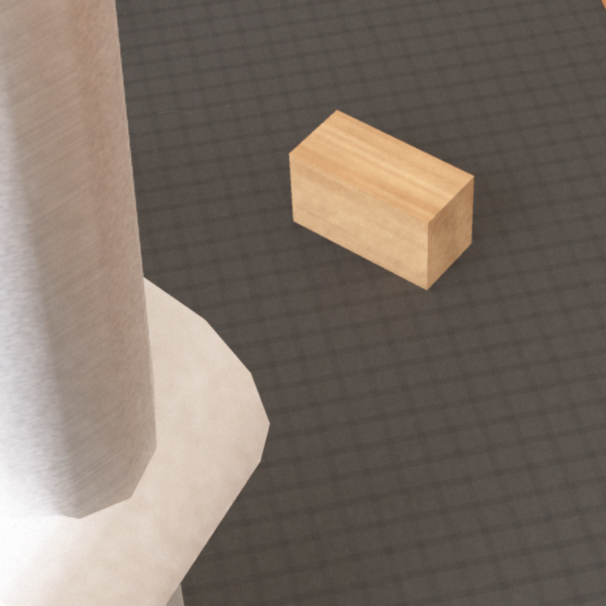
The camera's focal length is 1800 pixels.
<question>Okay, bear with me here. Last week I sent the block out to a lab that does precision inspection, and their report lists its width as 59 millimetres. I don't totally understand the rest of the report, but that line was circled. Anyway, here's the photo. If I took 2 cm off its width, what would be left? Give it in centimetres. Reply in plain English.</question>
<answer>Going by the figure you gave, it's 3.9 cm.</answer>
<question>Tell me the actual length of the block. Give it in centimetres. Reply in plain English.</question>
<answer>The true length of the block, not its pixel size, is 9.9 cm.</answer>
